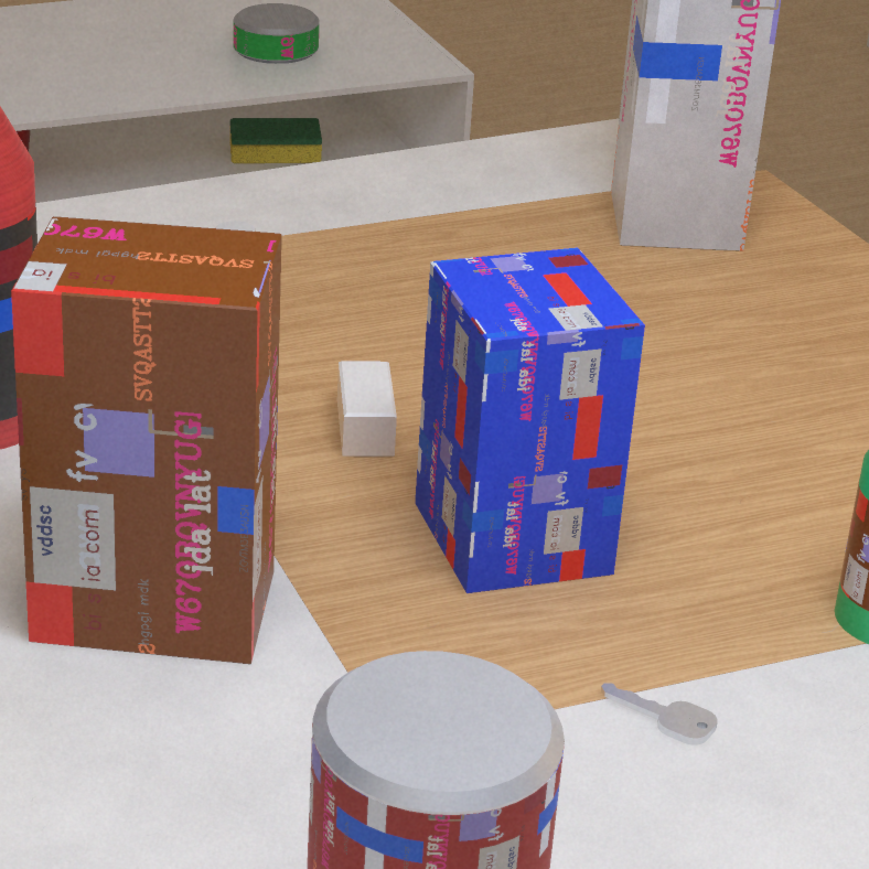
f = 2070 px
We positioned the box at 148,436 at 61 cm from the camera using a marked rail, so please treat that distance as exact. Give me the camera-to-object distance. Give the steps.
Distance from the camera = 61.0 cm (your figure)
Answer: 61.0 cm
